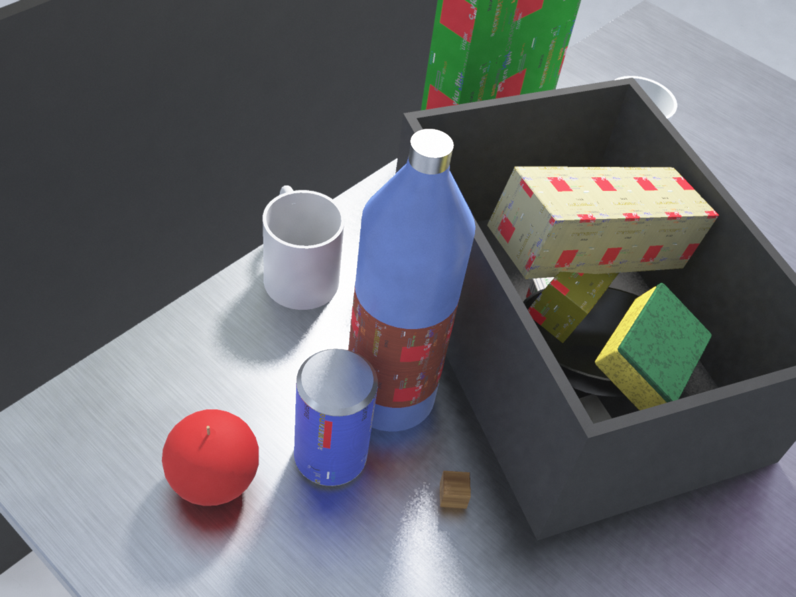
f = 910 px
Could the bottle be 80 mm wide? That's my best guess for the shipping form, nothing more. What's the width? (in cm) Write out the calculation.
Distance: about 72.1 cm
Opposite edges: (355, 274), (461, 285)
Size in pixels = sqrt((461 - 355)^2 + (285 - 274)^2) = 107 px
Actual size = distance * size in pixels / focal length = 72.1 * 107 / 910 = 8.5 cm
